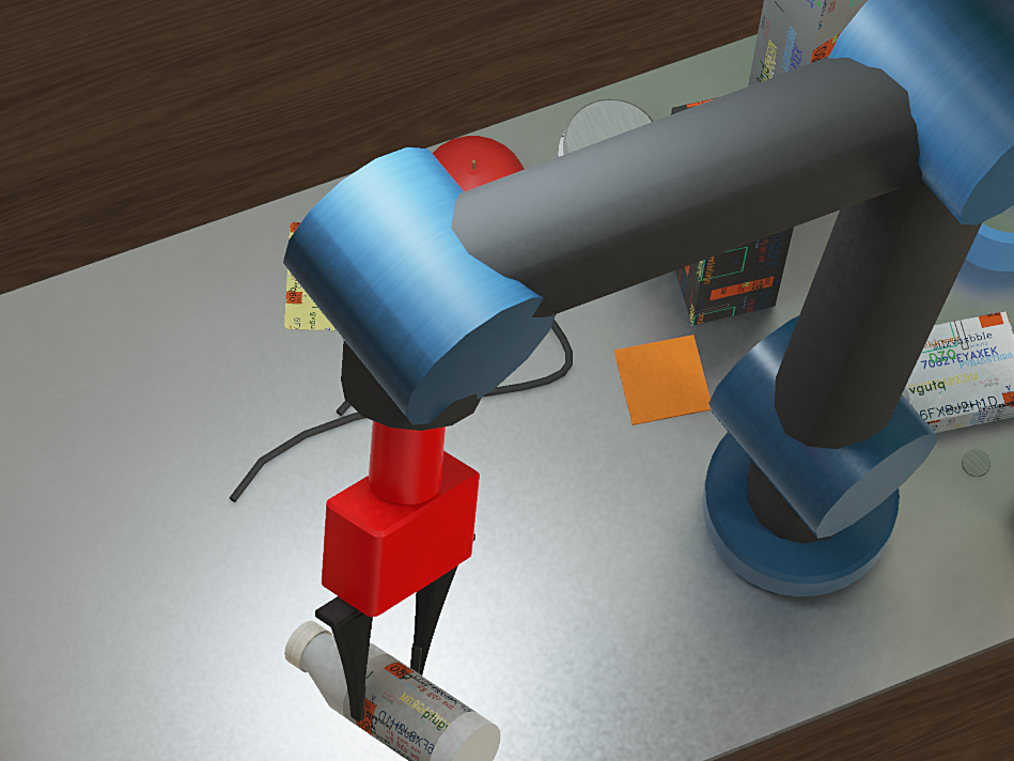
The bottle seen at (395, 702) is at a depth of 1.88 meters.
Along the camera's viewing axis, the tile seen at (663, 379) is 2.26 meters out.
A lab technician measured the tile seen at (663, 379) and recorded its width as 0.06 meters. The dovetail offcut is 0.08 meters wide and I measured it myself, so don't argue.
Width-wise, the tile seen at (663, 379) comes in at 0.06 meters.
